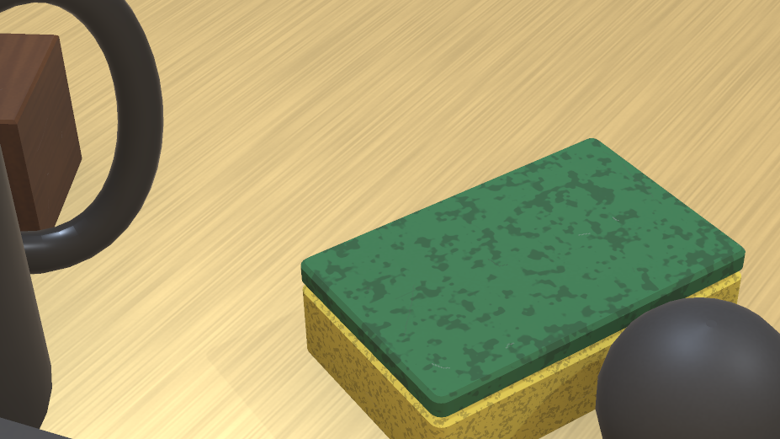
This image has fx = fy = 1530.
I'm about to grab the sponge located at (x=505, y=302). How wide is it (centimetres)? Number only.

6

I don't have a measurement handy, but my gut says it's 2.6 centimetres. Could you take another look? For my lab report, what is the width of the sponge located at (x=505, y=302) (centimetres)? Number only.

6

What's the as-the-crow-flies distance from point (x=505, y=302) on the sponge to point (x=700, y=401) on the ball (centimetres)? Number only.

5.4

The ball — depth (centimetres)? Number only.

29.5

